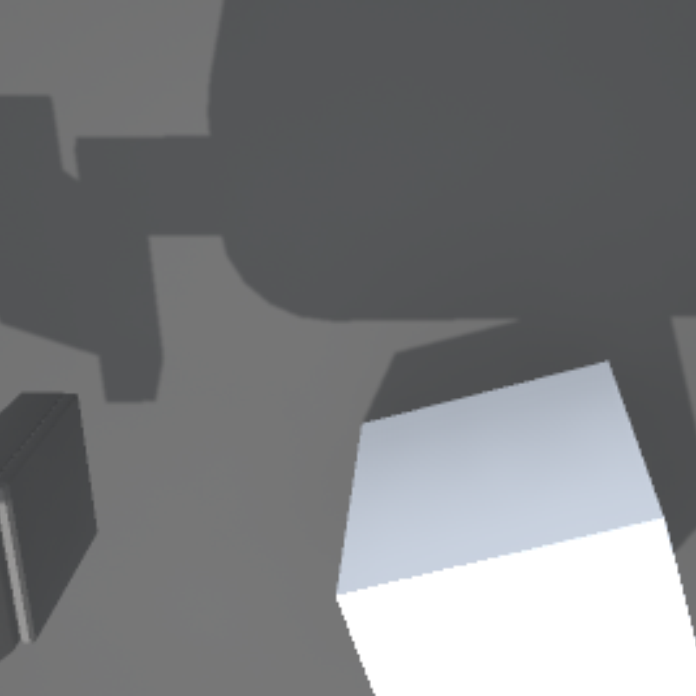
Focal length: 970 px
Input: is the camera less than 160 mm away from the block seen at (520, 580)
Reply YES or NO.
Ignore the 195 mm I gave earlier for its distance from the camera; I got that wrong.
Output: YES
